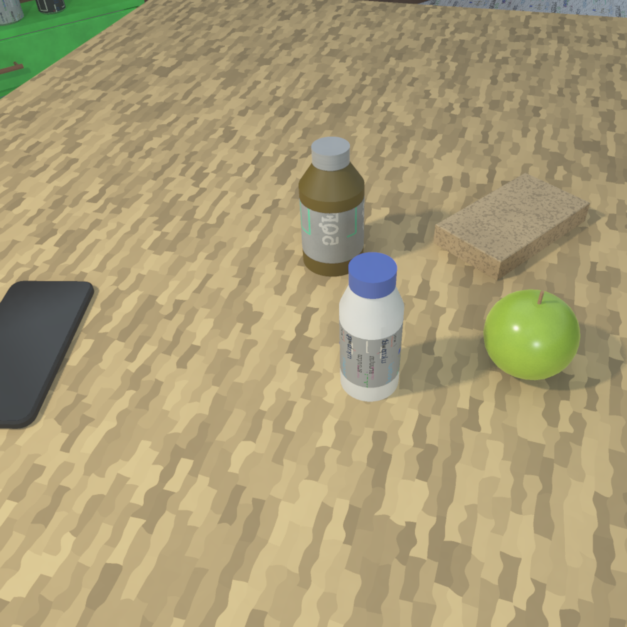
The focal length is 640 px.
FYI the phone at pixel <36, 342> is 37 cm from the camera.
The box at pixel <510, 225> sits 42 cm from the camera.
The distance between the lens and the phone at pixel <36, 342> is 37 cm.
